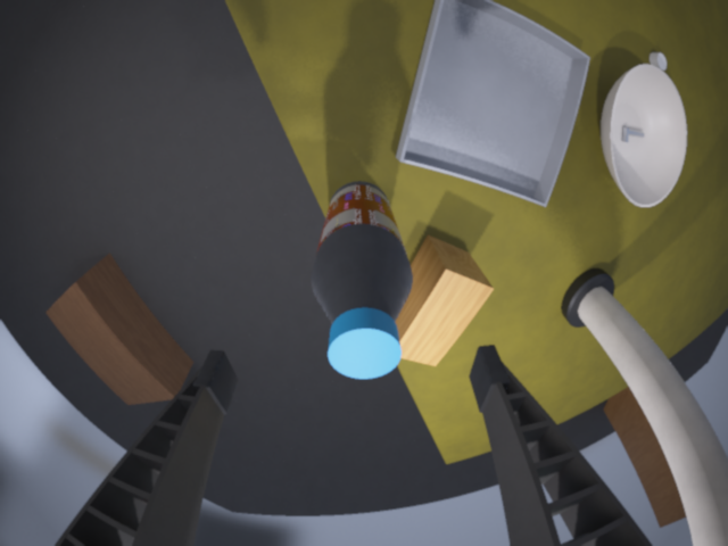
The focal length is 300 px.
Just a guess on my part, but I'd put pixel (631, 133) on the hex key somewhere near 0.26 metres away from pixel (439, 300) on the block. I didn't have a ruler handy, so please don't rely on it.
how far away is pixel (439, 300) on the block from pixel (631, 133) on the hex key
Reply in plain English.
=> As the crow flies, pixel (631, 133) on the hex key to pixel (439, 300) on the block is 0.303 metres.
